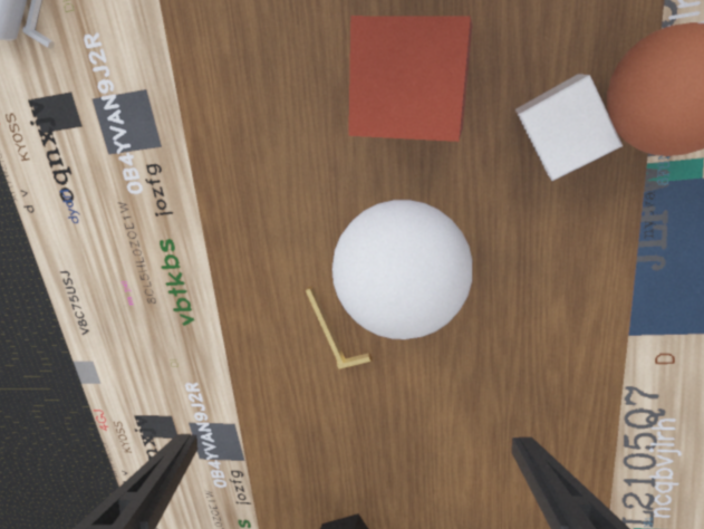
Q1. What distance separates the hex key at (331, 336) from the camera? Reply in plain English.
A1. The hex key at (331, 336) has a depth from the camera of 26.4 cm.

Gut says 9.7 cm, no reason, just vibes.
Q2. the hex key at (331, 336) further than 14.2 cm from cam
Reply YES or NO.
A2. YES

